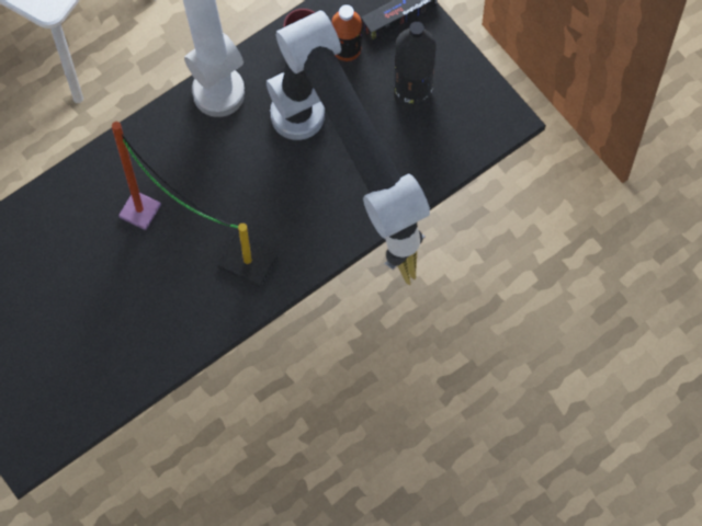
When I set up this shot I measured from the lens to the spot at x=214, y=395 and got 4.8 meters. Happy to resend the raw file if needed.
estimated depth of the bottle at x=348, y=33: 4.15 meters.
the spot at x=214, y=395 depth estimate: 4.8 meters.
